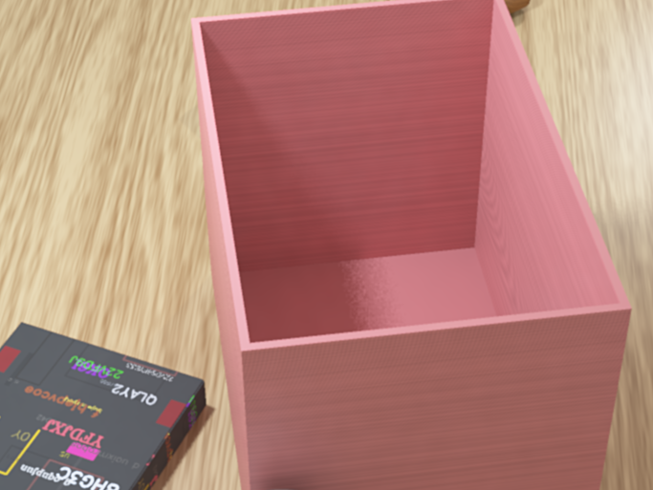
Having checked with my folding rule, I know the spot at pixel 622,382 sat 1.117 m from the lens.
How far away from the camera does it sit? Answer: 1.117 m
